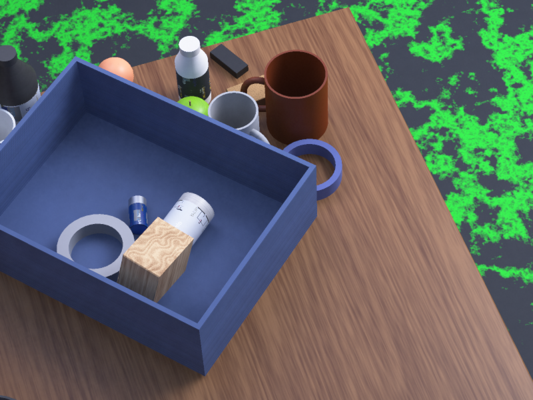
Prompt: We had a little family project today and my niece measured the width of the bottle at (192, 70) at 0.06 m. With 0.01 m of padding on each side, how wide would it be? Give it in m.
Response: 0.08 m.

